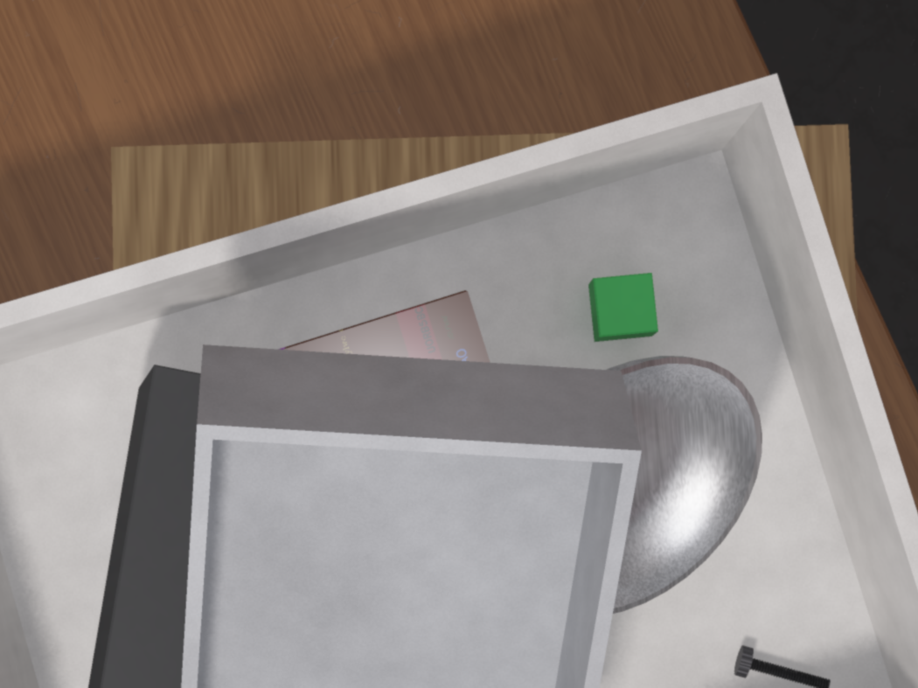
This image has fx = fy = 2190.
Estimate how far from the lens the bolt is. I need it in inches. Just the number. 40
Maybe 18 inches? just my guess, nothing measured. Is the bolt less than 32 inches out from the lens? no
